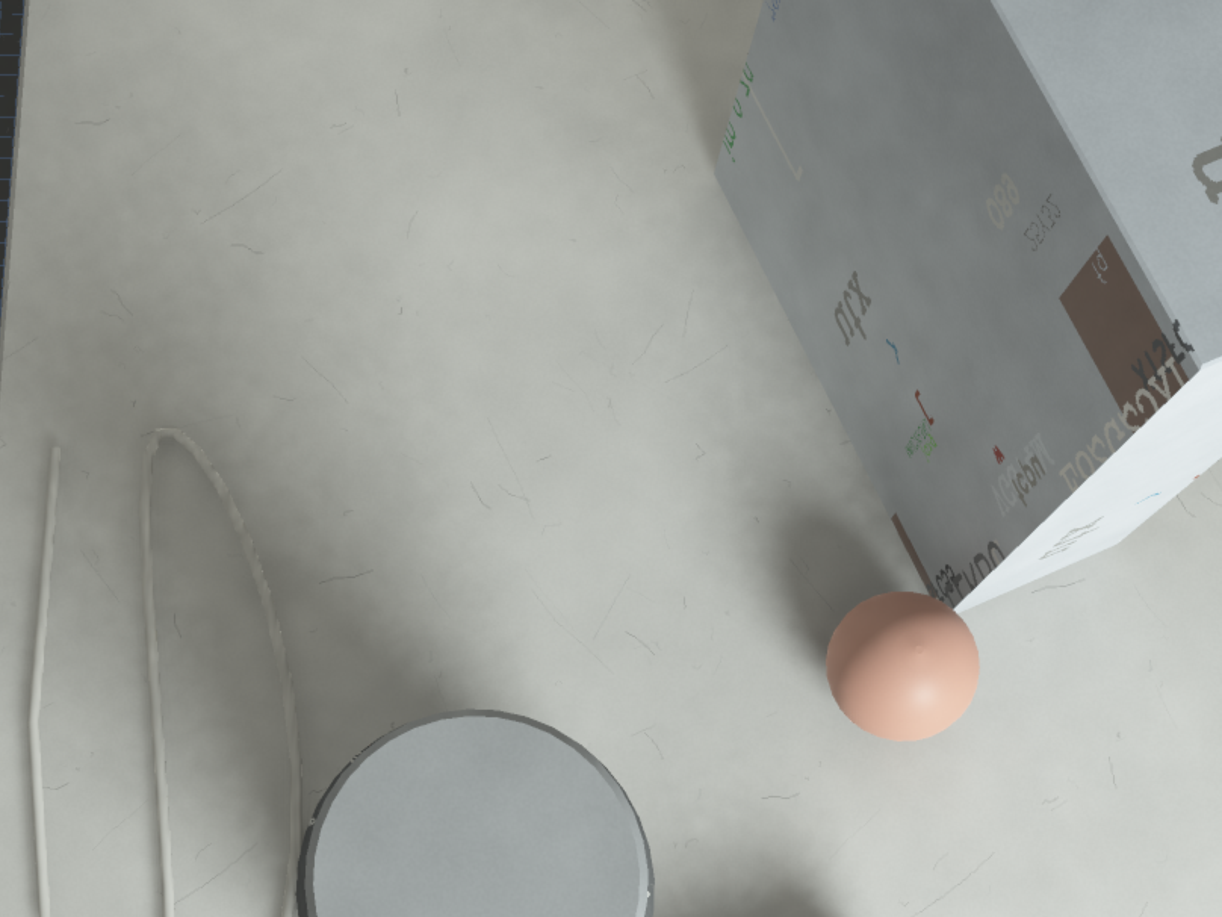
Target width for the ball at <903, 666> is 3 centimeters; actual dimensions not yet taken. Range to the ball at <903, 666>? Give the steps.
True size ≈ 4.2 cm
Edges: (826, 666), (979, 666)
Size in pixels = 979 - 826 = 153 px
Focal length ≈ 1980 px
Depth = focal length * true size / size in pixels = 1980 * 4.2 / 153 = 54.4 cm
